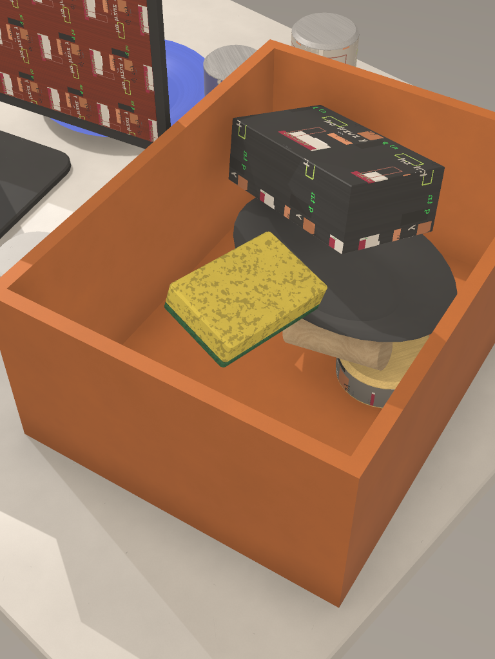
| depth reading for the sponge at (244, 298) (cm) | 71 |
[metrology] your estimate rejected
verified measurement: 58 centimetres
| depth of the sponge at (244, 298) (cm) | 58 |
